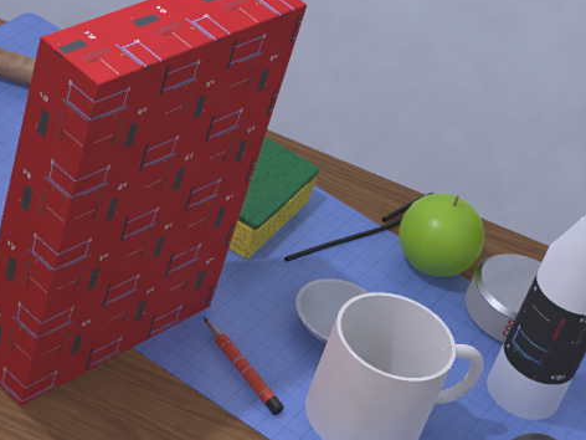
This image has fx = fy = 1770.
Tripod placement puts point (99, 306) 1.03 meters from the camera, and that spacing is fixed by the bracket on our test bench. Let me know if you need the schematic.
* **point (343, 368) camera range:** 1.05 meters
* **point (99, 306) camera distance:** 1.03 meters
